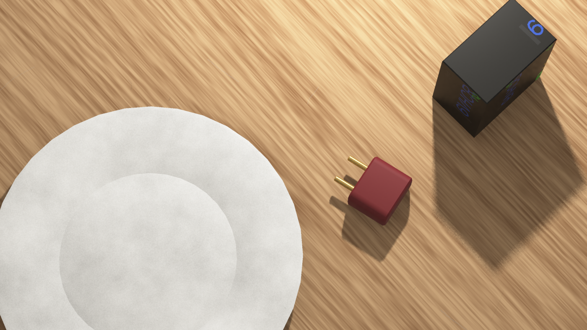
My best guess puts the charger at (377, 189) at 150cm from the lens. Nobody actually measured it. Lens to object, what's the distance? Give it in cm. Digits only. 119.8
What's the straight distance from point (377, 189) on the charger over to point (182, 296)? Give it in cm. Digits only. 16.4
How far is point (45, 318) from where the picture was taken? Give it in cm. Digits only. 118.3
